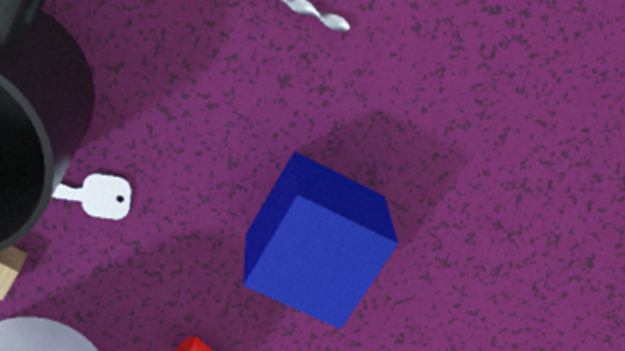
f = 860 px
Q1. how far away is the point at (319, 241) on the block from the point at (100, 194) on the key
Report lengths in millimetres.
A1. 103 mm

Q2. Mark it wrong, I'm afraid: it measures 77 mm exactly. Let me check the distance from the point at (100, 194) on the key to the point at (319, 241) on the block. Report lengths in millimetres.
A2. 77 mm

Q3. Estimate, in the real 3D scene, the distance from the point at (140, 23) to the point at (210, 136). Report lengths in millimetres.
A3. 42 mm

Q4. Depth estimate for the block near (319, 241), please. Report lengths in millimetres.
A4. 255 mm

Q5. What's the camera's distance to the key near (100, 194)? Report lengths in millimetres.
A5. 280 mm

